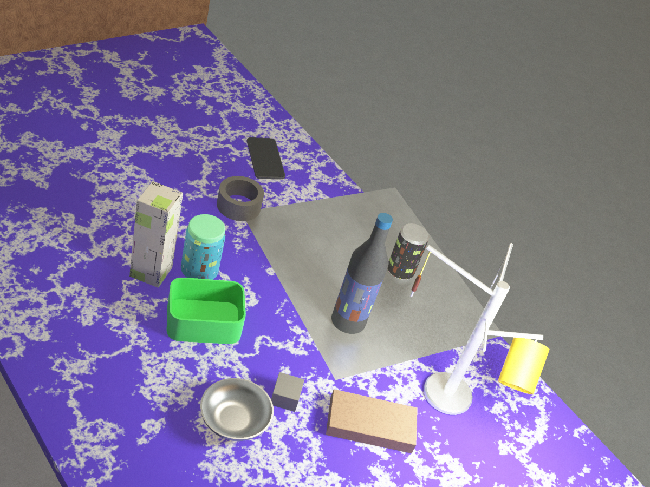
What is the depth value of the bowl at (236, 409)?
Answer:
It's 1.68 metres away.
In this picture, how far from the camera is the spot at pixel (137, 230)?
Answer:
Maybe 1.77 metres.
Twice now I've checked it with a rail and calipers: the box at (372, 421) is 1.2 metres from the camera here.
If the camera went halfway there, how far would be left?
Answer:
It works out to 0.6 metres.
